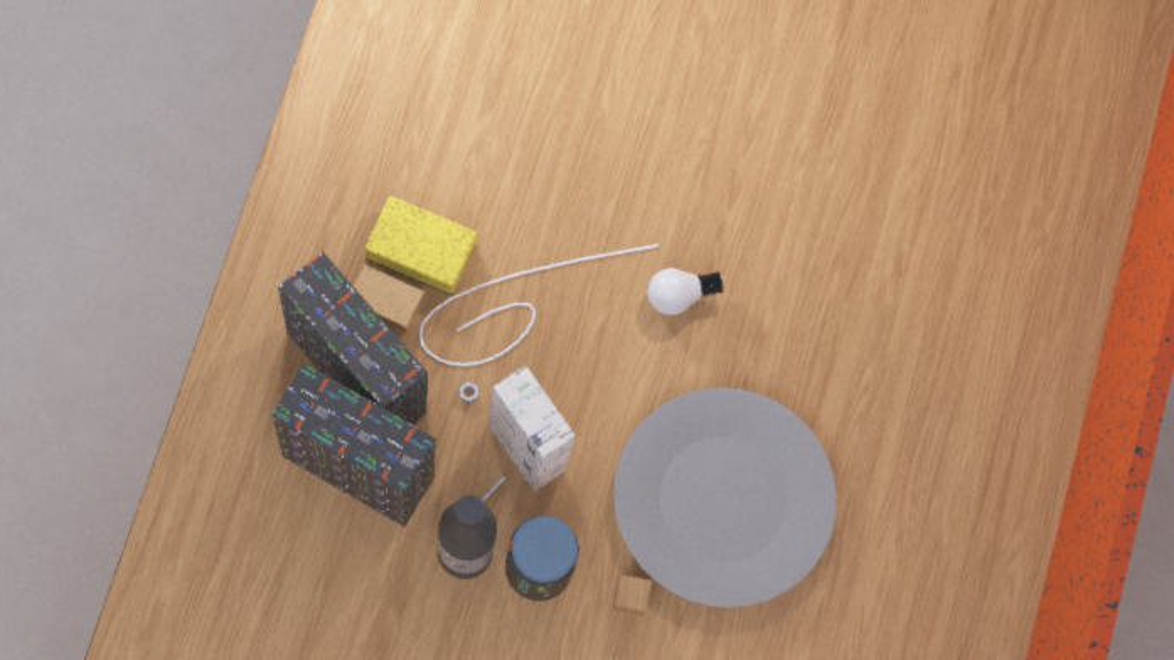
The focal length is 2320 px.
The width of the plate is 0.8 feet.
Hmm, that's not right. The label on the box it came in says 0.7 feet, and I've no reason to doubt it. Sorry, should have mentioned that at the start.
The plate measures 0.7 feet across.
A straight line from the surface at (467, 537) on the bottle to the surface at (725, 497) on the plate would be 1 foot long.
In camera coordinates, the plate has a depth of 7.4 feet.
